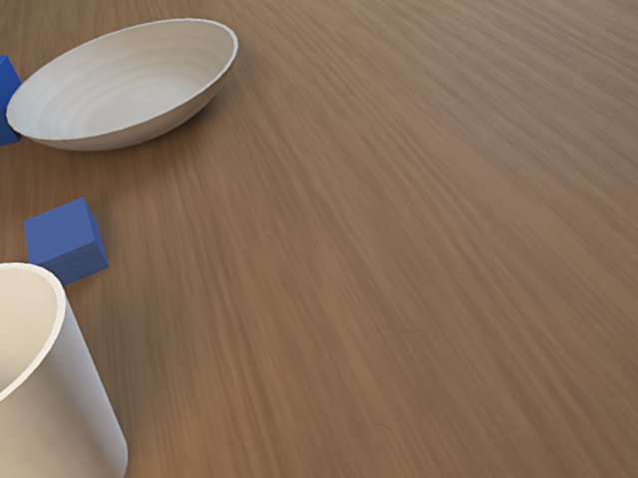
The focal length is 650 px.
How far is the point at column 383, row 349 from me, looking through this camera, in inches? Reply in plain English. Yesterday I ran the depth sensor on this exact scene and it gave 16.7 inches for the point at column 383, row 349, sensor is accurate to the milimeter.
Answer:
Using the given value, 16.7 inches.
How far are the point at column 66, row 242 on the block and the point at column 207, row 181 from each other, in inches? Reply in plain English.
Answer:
I get 5.7 inches.
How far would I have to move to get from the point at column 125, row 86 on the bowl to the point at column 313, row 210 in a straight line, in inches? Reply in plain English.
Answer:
Straight line: 14.8 inches.
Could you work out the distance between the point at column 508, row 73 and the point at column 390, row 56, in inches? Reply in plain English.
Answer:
5.4 inches
